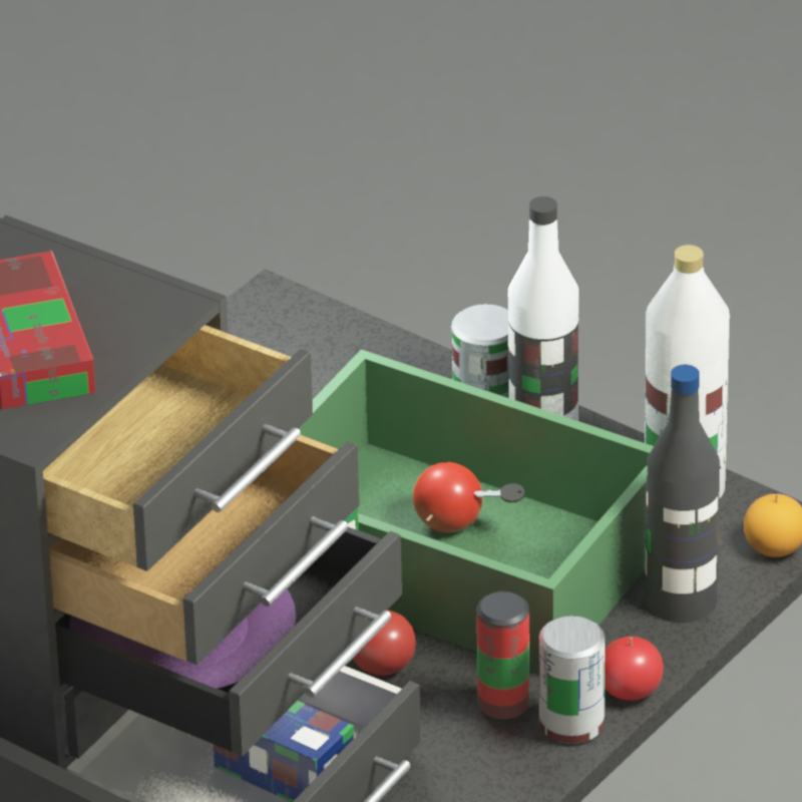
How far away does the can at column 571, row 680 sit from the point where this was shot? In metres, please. About 5.19 m
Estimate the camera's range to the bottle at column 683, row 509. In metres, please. About 5.31 m
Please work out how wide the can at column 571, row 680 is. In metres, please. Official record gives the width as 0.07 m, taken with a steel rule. 0.07 m
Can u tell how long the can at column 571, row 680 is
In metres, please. About 0.14 m
